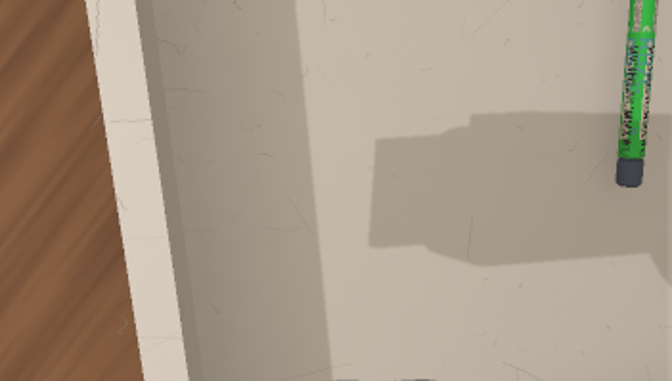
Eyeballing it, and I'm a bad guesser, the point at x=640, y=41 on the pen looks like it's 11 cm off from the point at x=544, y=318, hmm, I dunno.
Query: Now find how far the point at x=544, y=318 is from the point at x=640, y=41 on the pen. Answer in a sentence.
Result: A straight line from the point at x=640, y=41 on the pen to the point at x=544, y=318 would be 8.8 cm long.
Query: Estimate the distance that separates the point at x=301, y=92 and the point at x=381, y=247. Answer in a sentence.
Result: A string stretched from the point at x=301, y=92 to the point at x=381, y=247 would measure 5.1 cm.
